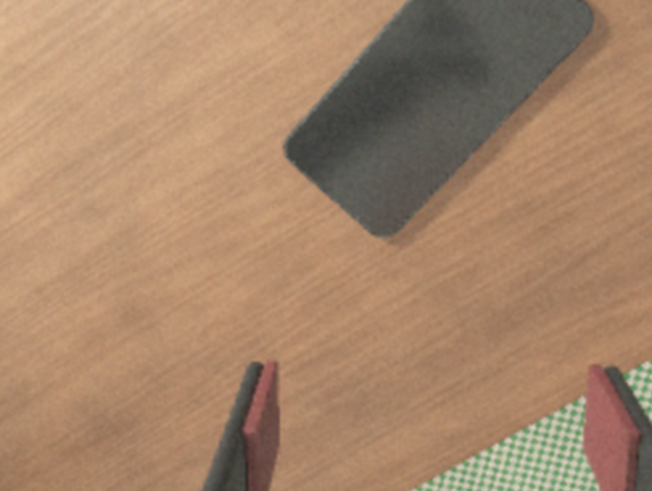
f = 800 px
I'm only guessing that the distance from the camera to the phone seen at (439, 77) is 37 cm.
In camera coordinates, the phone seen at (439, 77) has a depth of 37.6 cm.
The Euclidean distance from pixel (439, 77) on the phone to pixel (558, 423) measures 87.4 cm.
